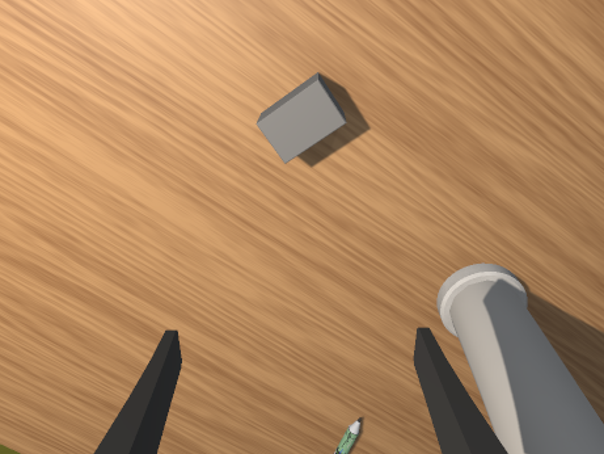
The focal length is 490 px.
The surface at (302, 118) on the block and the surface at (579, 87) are 25 cm apart.
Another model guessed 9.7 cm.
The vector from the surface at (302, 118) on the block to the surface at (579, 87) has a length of 25 cm.
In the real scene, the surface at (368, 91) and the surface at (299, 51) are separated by 7.2 cm, point to point.
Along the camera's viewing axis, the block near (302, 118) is 41.5 cm out.
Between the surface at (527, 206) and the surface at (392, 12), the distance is 23 cm.
